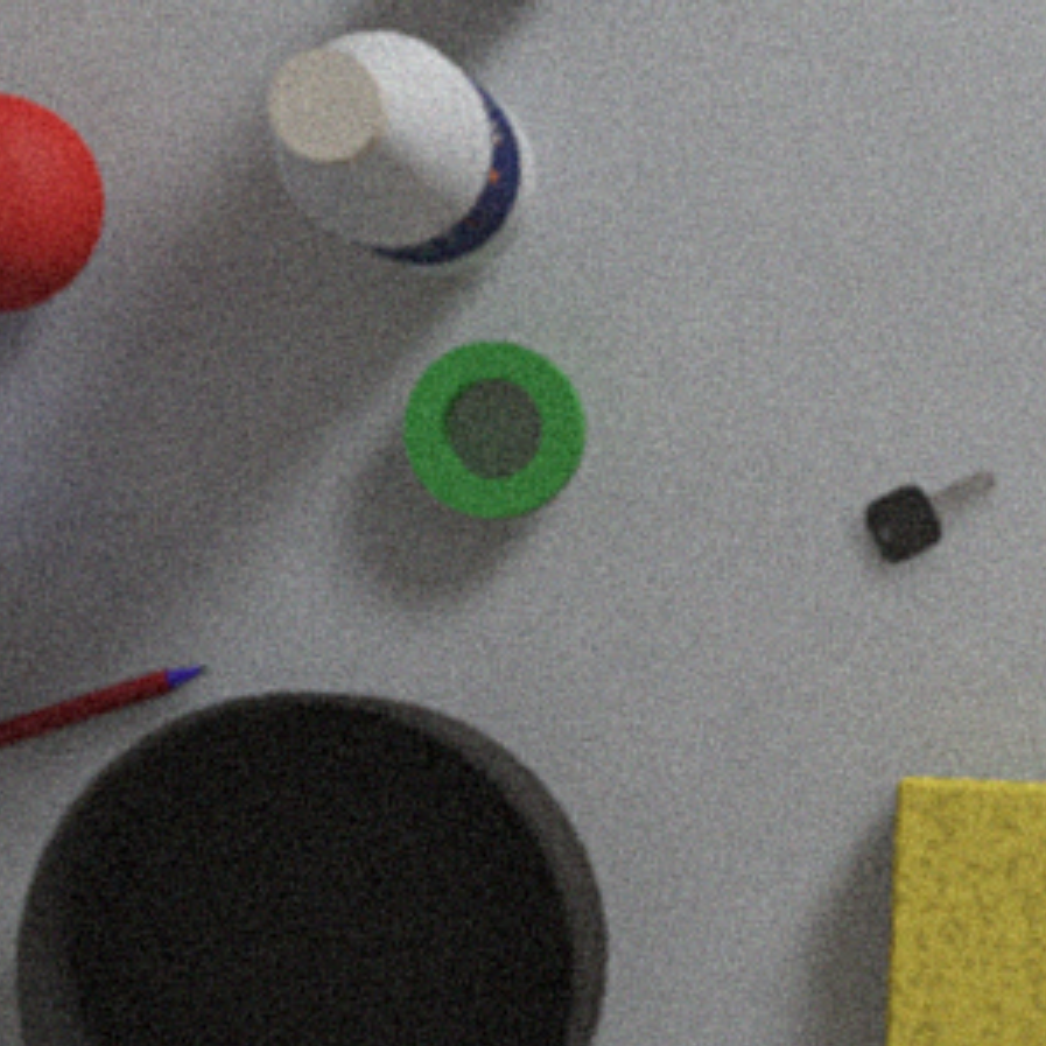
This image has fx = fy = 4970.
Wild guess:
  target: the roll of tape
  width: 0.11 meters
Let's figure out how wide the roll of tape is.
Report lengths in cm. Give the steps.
Depth ≈ 154.9 cm
Edge pixels: (431, 366), (557, 492)
Apparent span = √((557 − 431)² + (492 − 366)²) = 178 px
Real span = depth × apparent span / focal length = 154.9 × 178 / 4970 = 5.5 cm
